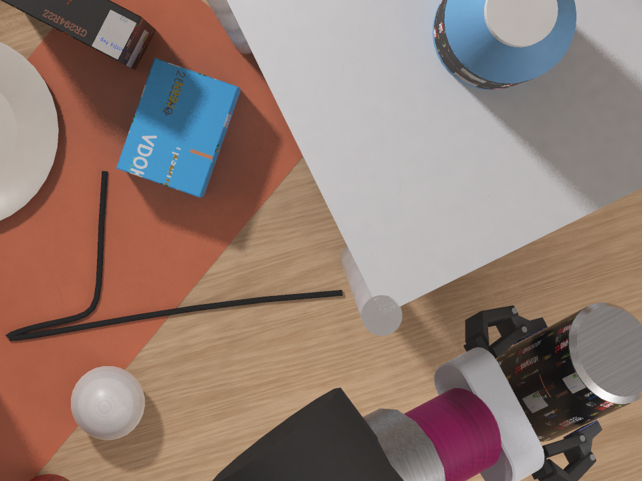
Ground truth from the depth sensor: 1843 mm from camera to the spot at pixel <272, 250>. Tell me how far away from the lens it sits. 1843 mm.
